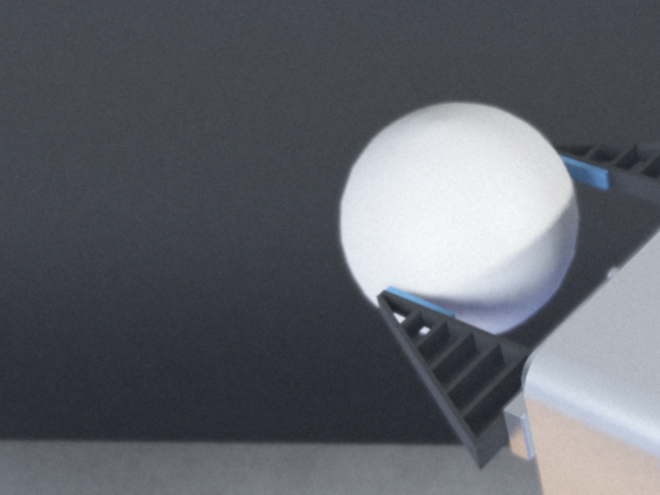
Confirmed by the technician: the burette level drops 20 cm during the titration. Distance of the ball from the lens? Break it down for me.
True span ≈ 6.4 cm
Opposite edges: (347, 187), (575, 239)
Apparent span = √((575 − 347)² + (239 − 187)²) = 234 px
Focal length ≈ 1580 px
Depth = focal length × true span / apparent span = 1580 × 6.4 / 234 = 43.2 cm
